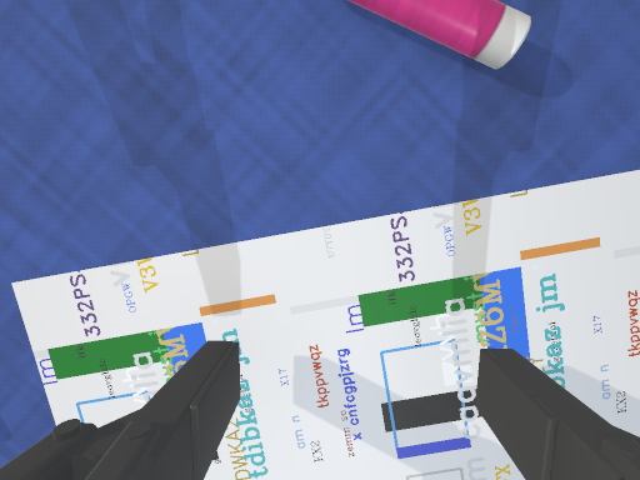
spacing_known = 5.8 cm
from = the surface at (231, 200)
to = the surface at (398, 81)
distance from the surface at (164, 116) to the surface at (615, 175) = 13.1 cm.
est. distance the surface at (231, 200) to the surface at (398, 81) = 5.8 cm.
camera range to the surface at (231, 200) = 9.1 cm.
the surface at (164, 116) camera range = 8.8 cm.
